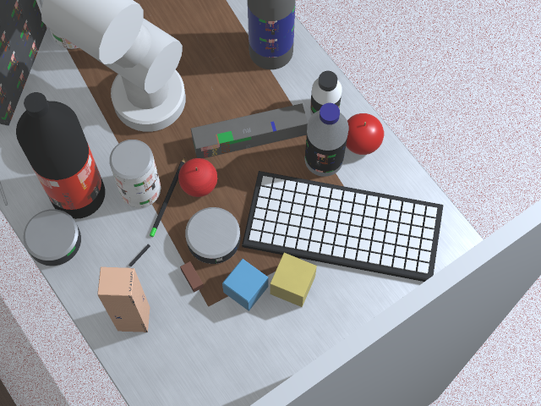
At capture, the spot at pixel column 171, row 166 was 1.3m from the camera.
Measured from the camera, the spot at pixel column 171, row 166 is 1.3m away.
